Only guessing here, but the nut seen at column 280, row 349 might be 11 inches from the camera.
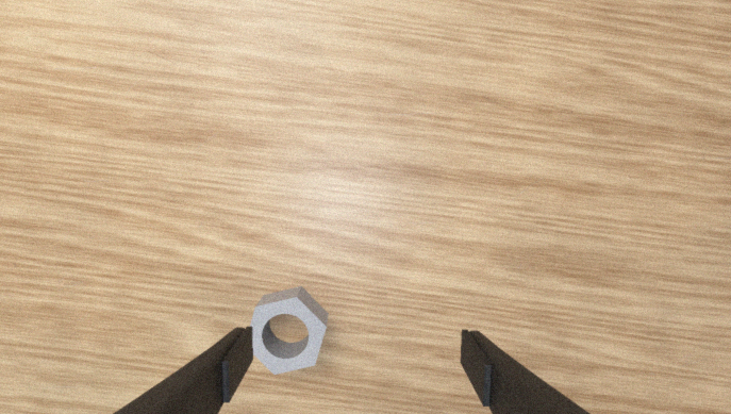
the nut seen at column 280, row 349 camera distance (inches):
9
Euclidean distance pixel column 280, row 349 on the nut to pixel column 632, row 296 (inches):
8
